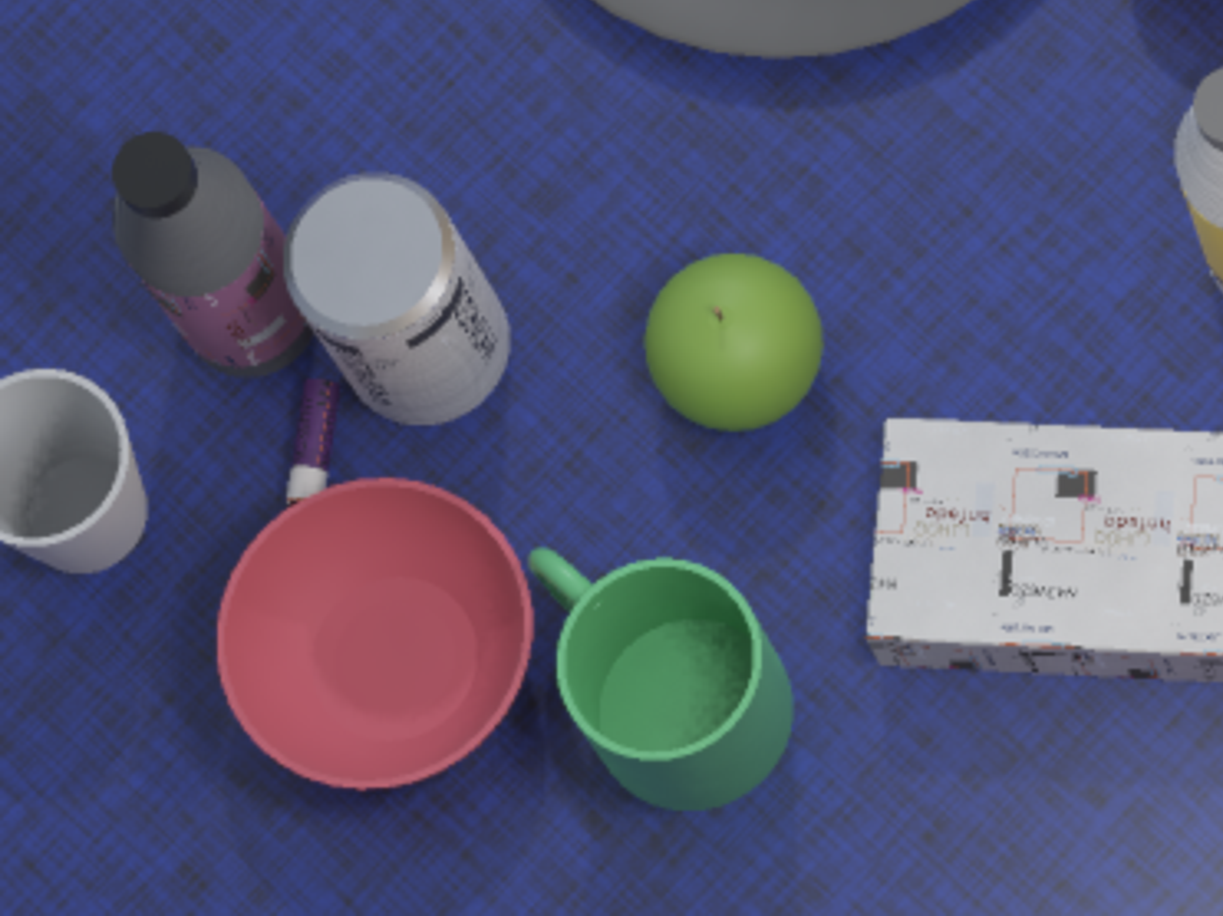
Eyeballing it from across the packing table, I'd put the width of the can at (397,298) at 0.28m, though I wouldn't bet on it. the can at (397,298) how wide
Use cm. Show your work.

Distance from the camera ≈ 299.1 cm
Edge pixels: (324, 344), (470, 254)
Size in the image = sqrt((470 - 324)^2 + (344 - 254)^2) = 172 px
Focal length ≈ 7930 px
Physical size = distance from the camera * size in the image / focal length = 299.1 * 172 / 7930 = 6.5 cm
